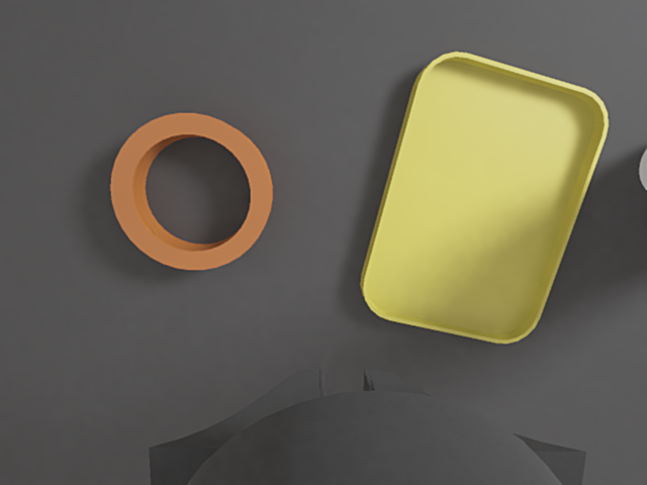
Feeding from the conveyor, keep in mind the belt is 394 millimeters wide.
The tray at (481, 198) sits 296 millimeters from the camera.
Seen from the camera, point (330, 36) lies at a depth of 270 millimeters.
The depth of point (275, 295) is 302 millimeters.
